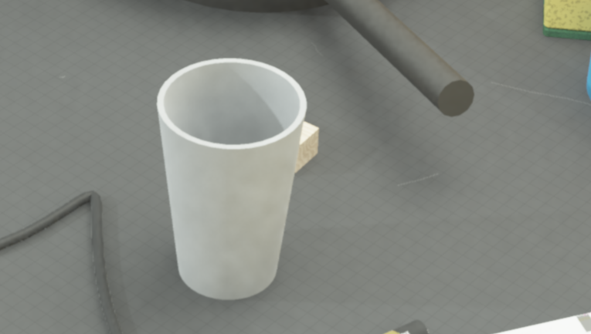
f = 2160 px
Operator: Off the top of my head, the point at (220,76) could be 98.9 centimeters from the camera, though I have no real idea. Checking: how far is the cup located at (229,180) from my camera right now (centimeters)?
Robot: 106.6
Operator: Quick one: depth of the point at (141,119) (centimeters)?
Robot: 124.4
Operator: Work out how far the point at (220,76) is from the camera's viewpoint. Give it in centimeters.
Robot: 111
